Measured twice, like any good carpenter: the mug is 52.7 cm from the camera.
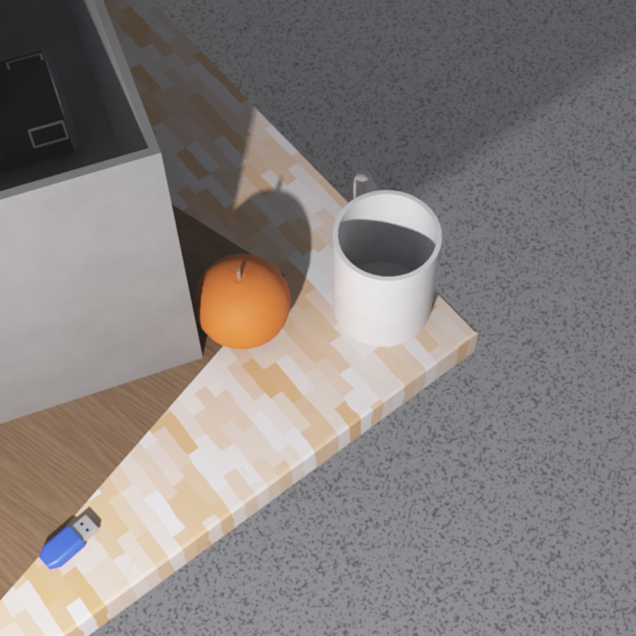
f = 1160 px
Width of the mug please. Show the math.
Distance from the camera ≈ 52.7 cm (your figure)
Endpoints: (332, 253), (437, 268)
Size in pixels = √((437 - 332)² + (268 - 253)²) = 106 px
True size = distance from the camera × size in pixels / focal length = 52.7 × 106 / 1160 = 4.8 cm
